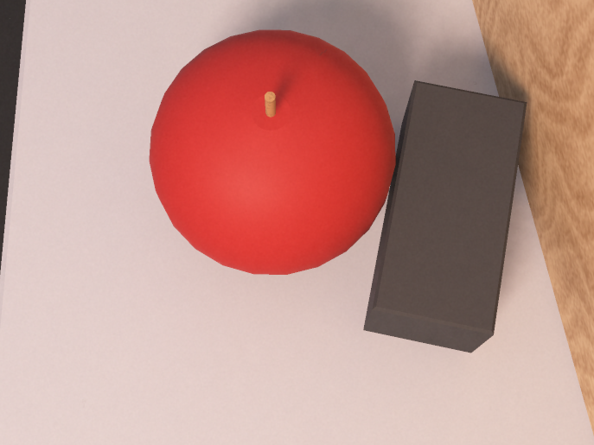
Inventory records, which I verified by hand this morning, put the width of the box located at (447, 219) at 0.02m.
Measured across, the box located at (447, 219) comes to 0.02m.
